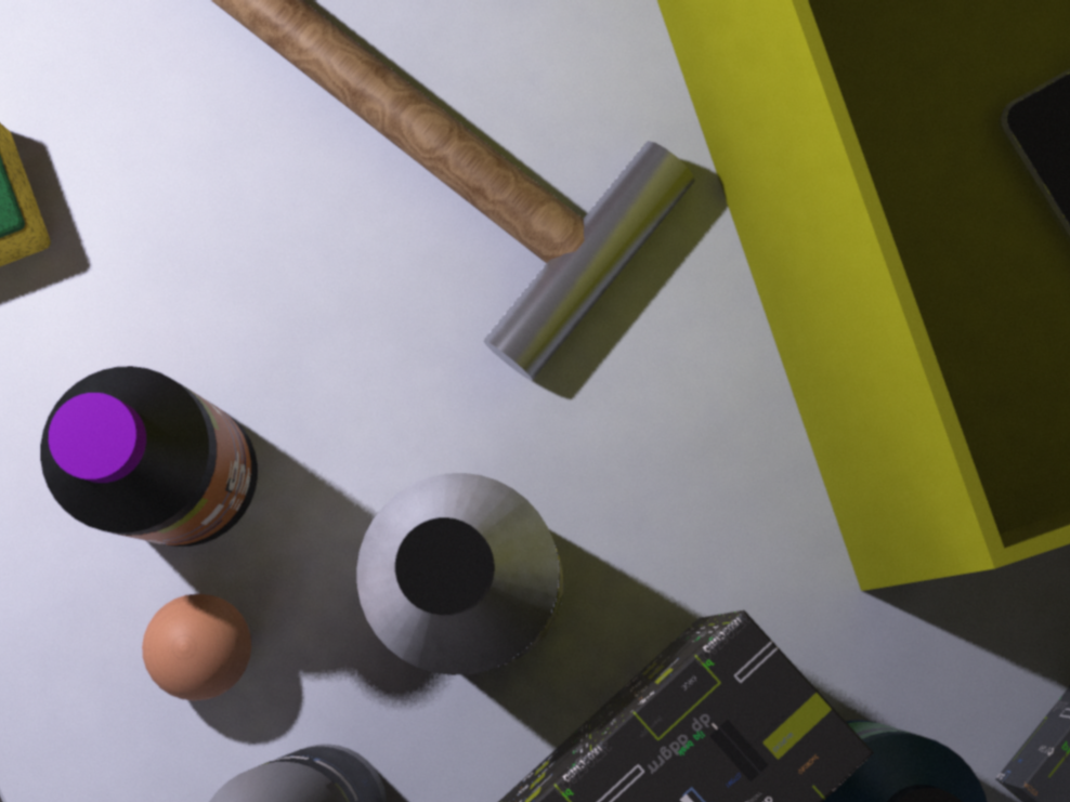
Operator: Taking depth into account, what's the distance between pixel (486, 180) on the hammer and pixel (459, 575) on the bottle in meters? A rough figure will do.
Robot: about 0.23 m
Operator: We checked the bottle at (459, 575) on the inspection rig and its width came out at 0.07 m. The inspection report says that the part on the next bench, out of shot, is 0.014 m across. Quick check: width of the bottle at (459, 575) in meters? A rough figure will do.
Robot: 0.07 m
